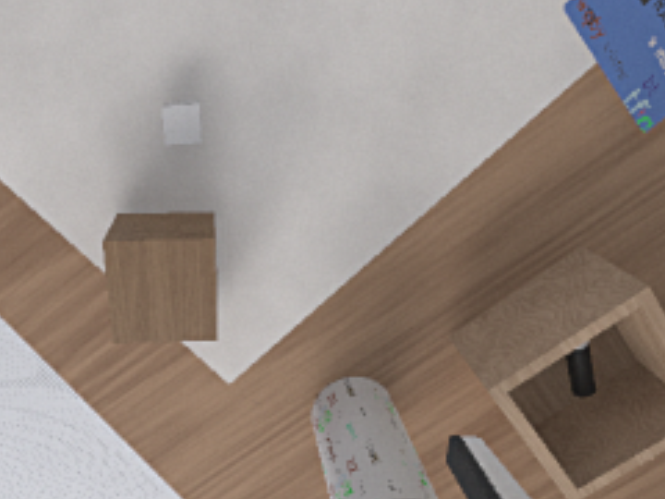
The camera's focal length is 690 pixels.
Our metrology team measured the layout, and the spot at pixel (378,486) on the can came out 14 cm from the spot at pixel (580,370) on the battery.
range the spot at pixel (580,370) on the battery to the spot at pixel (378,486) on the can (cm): 14
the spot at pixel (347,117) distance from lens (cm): 31
